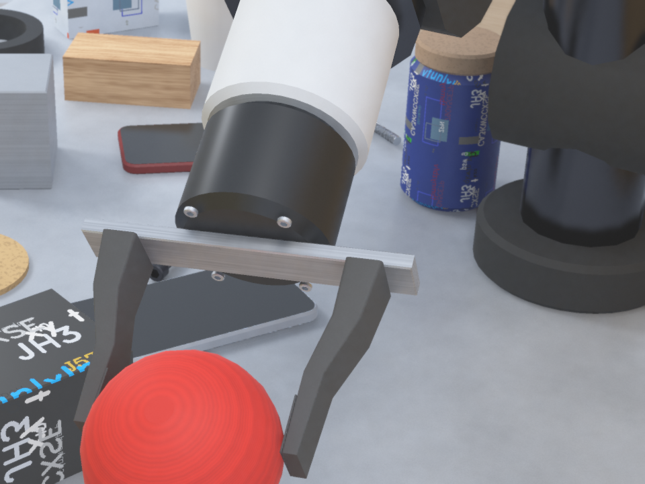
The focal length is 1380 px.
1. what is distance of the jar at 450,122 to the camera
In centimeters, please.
~95.6 cm
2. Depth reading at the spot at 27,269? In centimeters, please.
~89.5 cm
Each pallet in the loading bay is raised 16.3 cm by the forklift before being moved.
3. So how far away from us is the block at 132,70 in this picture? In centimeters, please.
~112.2 cm
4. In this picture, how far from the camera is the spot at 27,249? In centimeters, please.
~92 cm
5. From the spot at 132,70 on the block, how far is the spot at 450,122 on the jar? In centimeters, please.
~29.9 cm
